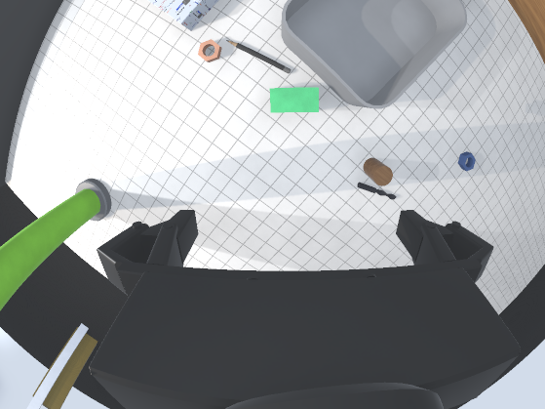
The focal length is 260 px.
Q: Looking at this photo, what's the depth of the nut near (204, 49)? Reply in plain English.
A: It's about 35.2 cm away.
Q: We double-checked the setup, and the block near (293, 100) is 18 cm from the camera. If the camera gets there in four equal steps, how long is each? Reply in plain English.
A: It works out to 4.5 cm.
